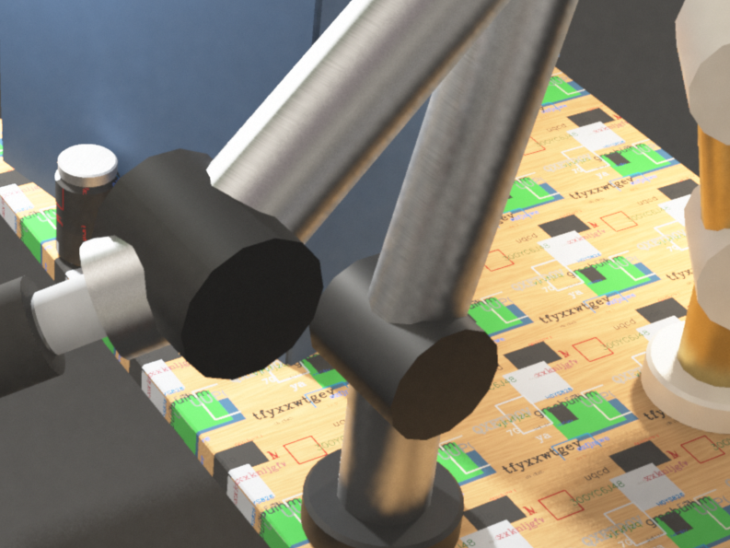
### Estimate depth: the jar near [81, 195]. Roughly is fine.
1.9 m

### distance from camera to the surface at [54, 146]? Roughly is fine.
2 m

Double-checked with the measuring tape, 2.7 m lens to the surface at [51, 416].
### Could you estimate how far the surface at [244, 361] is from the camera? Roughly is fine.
1.2 m

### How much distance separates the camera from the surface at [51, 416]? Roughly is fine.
2.7 m

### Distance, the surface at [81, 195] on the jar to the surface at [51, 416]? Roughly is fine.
0.9 m

